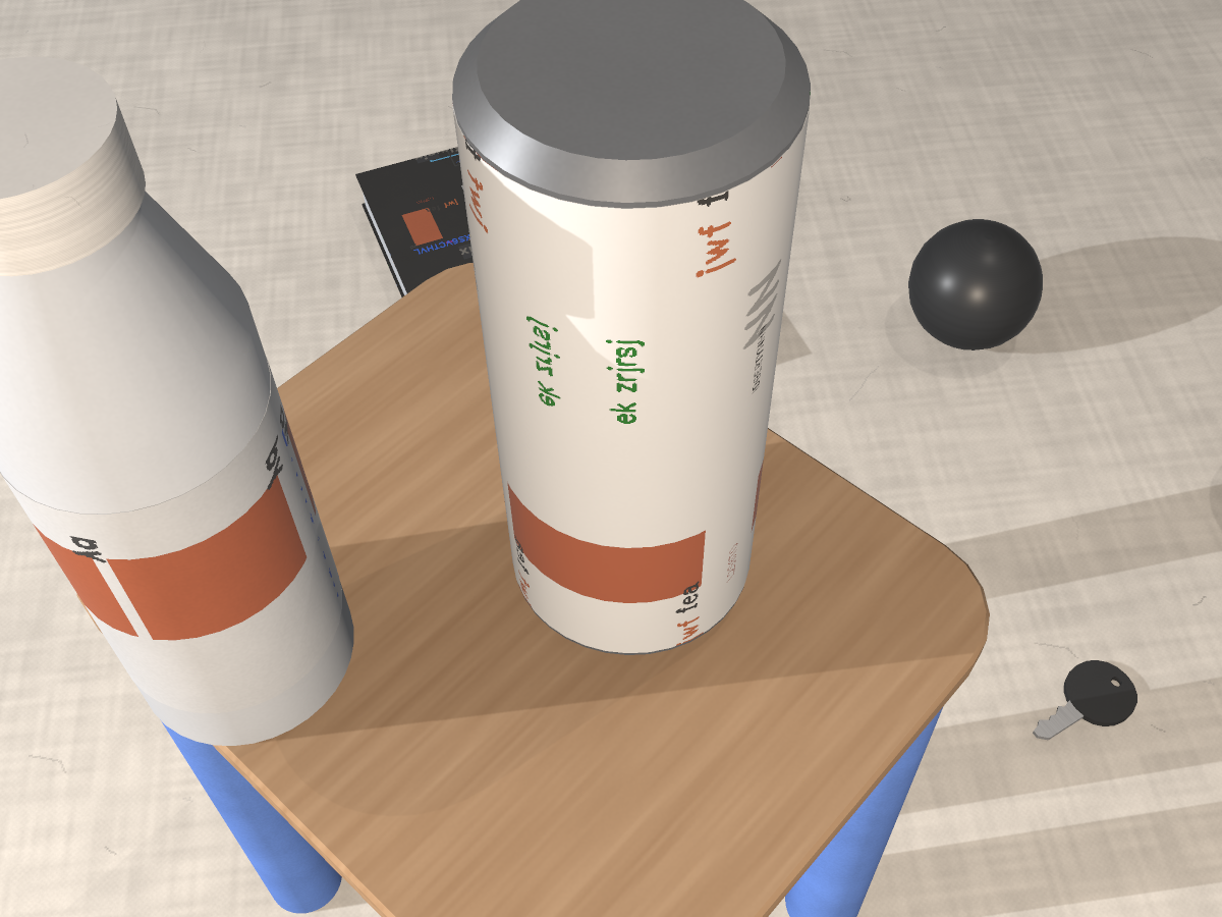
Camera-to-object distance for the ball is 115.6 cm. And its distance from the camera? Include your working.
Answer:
Depth = 115.6 cm (given)
No estimate is needed, so the answer is 115.6 cm.
